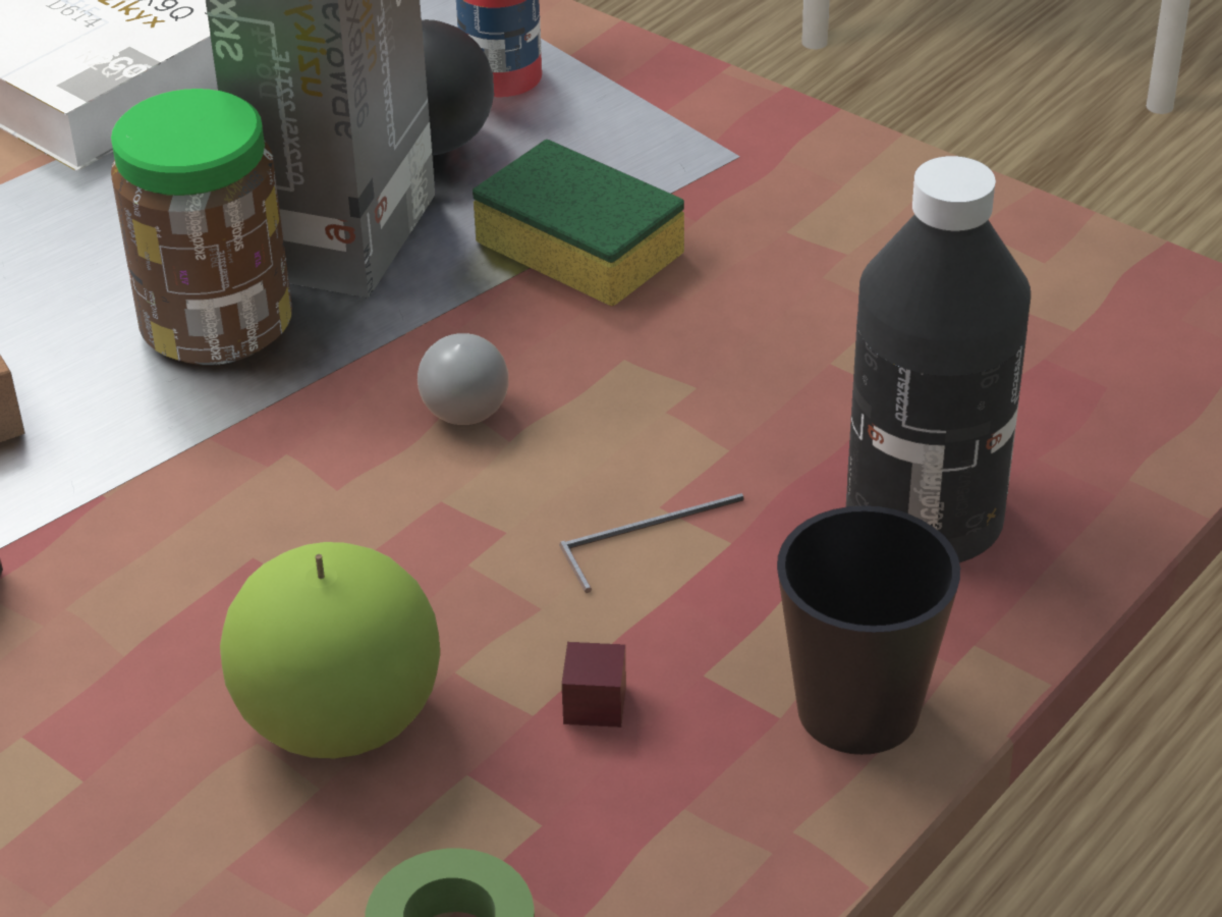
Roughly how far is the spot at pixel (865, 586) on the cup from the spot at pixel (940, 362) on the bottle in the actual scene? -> about 9 centimetres
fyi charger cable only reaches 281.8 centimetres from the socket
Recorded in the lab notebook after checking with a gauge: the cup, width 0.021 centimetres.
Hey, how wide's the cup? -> Roughly 6 centimetres. The 0.021 centimetres figure must have the wrong number or unit.
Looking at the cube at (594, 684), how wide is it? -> about 2.4 centimetres
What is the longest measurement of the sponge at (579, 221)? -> about 9.5 centimetres
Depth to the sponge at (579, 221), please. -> about 112.8 centimetres
